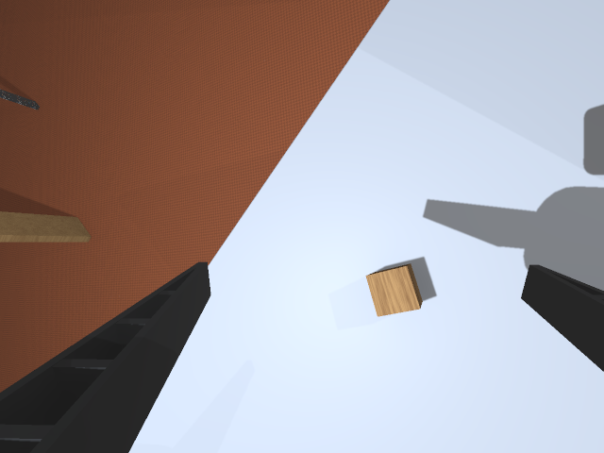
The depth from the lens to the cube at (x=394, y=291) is 231 mm.
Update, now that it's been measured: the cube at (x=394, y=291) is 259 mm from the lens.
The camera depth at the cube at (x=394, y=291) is 259 mm.
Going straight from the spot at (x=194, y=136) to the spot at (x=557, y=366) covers 1780 mm.
